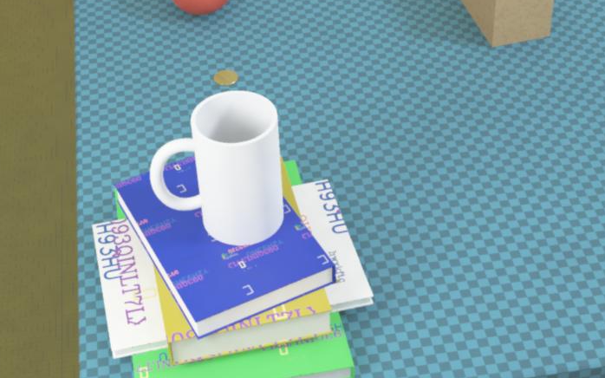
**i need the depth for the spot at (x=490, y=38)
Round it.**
125 centimeters

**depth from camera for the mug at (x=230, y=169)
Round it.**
89 centimeters

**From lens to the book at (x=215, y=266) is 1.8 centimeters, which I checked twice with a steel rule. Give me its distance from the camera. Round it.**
I think there's been a mix-up: it looks like 93 centimeters, not 1.8 centimeters.

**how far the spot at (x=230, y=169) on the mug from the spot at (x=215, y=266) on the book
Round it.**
9 centimeters

